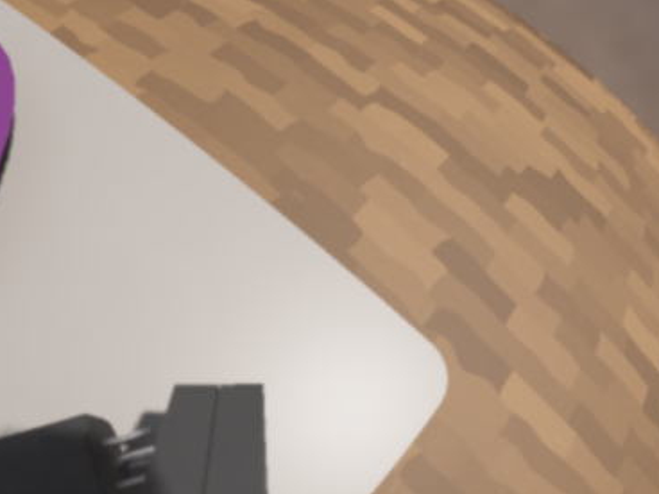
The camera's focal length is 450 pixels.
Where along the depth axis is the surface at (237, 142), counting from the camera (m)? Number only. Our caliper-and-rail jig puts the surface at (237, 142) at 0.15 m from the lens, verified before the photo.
0.15
